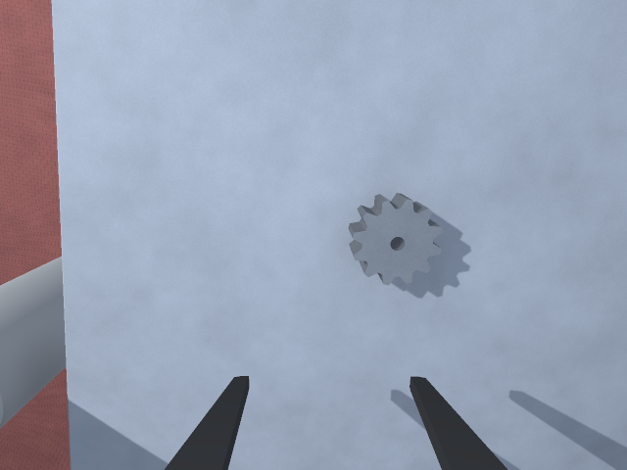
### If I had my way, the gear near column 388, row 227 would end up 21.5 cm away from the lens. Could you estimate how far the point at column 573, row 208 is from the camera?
Around 20.8 cm.

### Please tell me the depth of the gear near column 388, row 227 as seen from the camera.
I'd estimate 18.7 cm.

